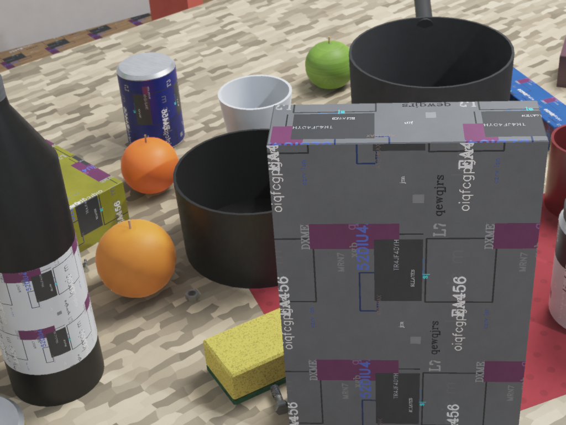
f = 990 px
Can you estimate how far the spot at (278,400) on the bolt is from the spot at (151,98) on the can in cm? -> 48.7 cm
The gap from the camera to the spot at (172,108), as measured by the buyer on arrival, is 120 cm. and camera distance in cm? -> 120 cm
